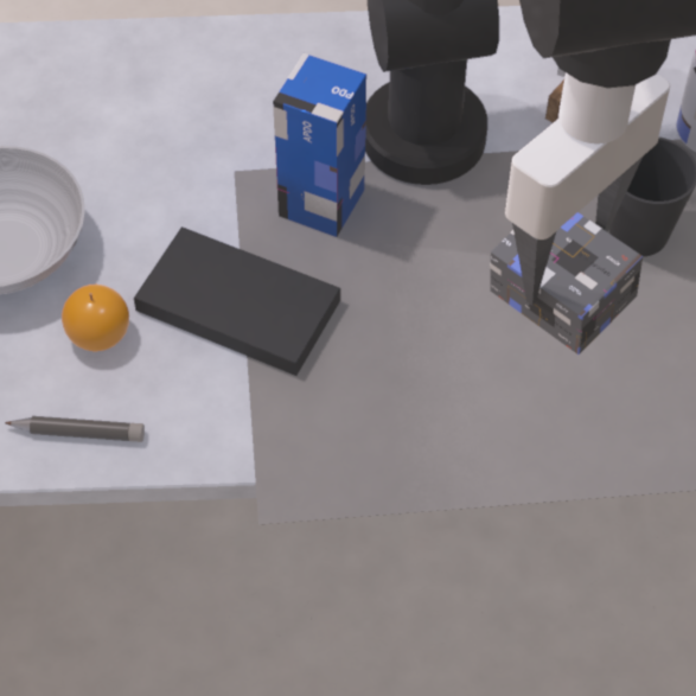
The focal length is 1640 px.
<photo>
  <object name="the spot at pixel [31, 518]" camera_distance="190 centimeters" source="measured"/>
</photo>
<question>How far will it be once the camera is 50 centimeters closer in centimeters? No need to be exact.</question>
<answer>140 centimeters.</answer>
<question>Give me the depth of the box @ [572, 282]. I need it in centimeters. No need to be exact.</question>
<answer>Approximately 106 centimeters.</answer>
